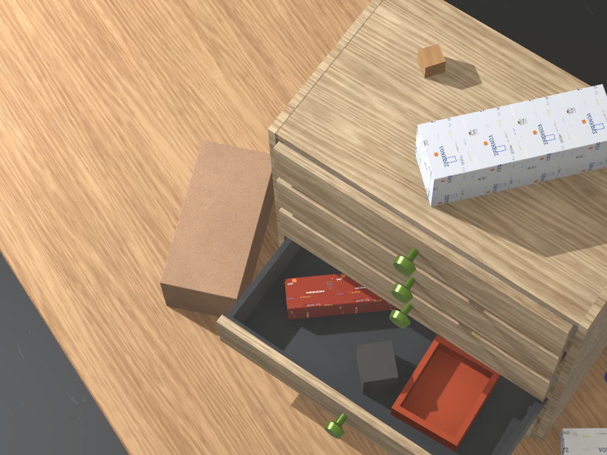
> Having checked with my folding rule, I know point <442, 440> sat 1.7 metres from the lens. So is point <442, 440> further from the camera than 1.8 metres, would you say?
No.
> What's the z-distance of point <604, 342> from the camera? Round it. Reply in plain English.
Point <604, 342> sits 1.8 metres from the camera.
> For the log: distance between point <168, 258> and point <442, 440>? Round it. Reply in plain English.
Going straight from point <168, 258> to point <442, 440> covers 0.4 metres.
